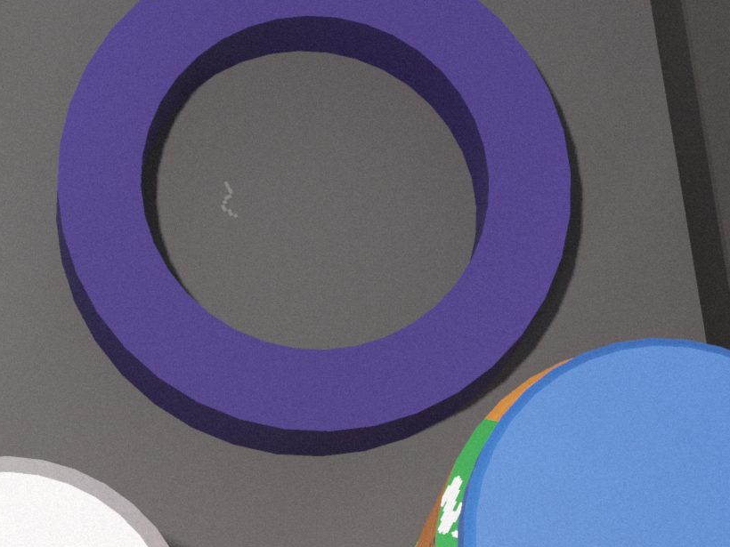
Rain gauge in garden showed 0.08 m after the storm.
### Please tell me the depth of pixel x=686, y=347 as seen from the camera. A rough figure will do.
0.71 m

